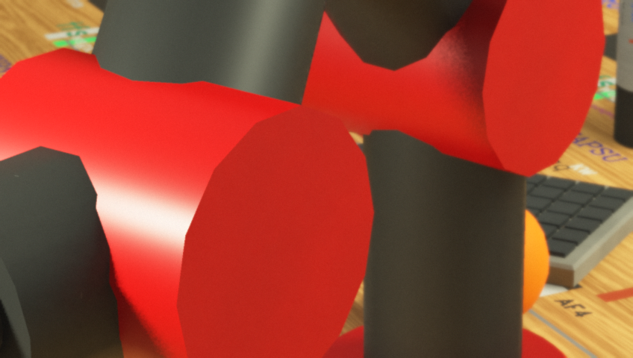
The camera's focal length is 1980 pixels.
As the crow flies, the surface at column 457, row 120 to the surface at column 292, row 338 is 22 centimetres.
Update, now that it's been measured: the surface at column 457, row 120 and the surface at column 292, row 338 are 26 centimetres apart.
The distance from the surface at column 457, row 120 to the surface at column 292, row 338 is 26 centimetres.
